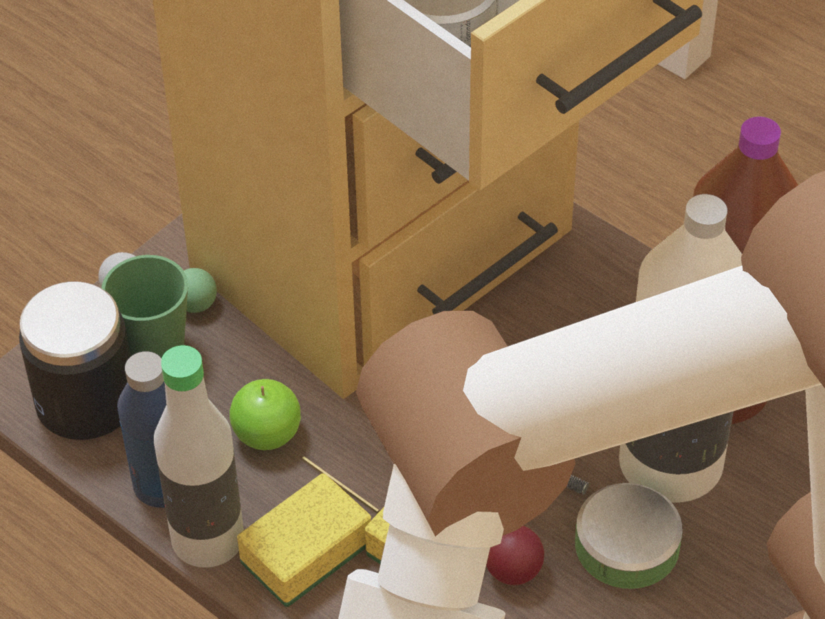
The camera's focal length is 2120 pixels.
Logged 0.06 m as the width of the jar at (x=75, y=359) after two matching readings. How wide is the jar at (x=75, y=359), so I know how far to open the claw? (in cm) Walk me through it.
Real size = 6.0 cm (from the question)
No estimate is needed, so the answer is 6.0 cm.
